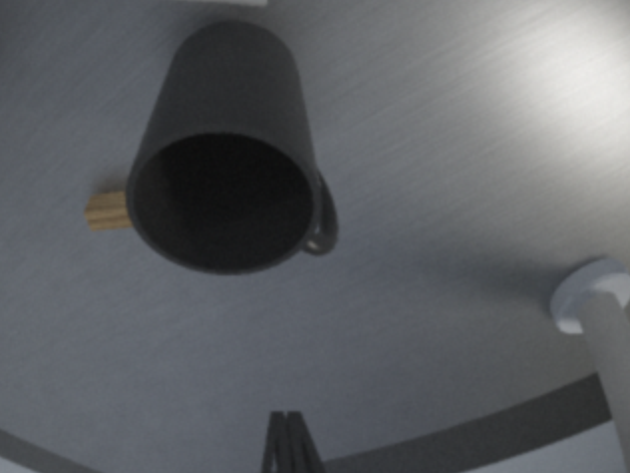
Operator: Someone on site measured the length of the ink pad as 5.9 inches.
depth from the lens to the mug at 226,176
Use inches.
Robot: I'd say 8.9 inches.
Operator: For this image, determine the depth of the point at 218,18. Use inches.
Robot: I'd say 8.3 inches.
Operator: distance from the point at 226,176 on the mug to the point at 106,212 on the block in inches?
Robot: roughly 3.8 inches
